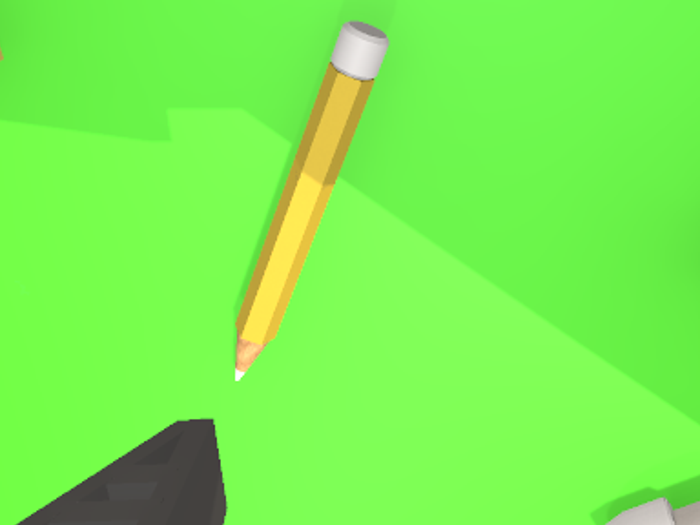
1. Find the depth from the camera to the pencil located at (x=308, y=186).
18.1 cm
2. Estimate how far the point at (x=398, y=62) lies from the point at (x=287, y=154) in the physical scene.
3.3 cm
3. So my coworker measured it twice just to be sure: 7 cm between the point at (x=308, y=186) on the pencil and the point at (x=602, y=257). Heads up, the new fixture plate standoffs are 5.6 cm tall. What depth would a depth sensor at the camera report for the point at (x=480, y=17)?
16.9 cm
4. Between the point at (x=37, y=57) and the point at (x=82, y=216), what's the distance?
3.8 cm
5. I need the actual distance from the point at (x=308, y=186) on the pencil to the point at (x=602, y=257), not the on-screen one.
7 cm
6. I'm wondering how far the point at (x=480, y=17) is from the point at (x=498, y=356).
8.4 cm
